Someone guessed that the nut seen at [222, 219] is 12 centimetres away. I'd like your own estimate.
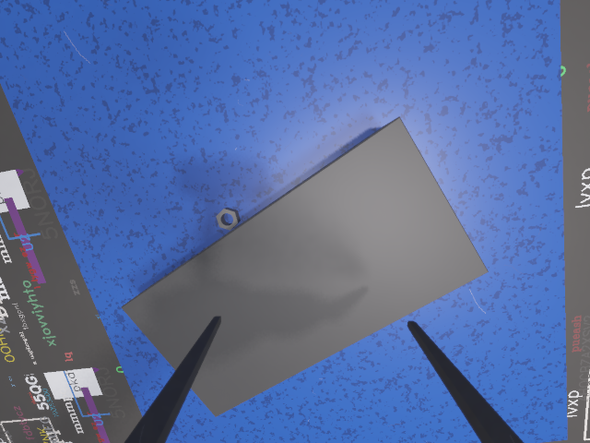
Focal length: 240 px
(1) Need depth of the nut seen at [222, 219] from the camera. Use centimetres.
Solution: 19.9 centimetres
